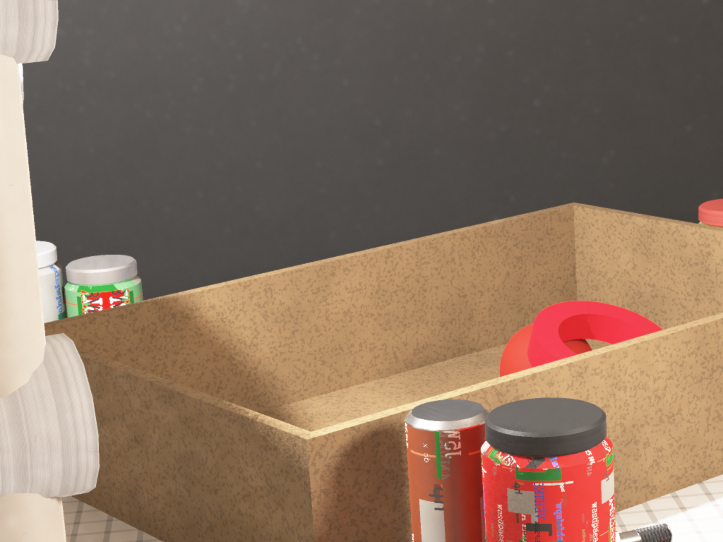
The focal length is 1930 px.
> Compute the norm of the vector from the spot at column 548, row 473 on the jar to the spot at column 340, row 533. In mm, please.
about 176 millimeters
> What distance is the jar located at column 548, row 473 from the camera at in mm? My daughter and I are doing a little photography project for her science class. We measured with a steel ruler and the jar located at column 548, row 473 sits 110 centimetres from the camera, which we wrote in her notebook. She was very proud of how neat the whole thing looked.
1100 millimeters
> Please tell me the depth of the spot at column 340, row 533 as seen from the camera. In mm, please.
about 1217 millimeters
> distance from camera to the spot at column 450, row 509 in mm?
about 1170 millimeters
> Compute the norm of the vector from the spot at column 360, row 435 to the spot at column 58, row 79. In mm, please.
about 877 millimeters
